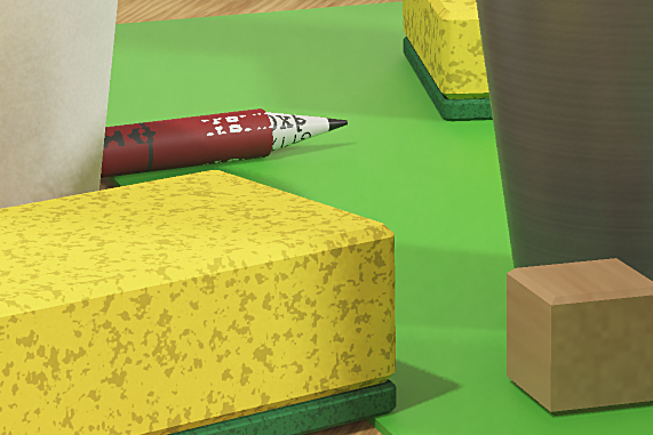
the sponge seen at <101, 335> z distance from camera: 0.484 m
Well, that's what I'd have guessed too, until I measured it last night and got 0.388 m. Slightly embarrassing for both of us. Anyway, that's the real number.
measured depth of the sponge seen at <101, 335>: 0.388 m
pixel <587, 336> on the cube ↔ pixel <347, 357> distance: 0.036 m
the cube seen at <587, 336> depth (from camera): 0.418 m
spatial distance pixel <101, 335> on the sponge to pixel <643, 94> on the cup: 0.105 m
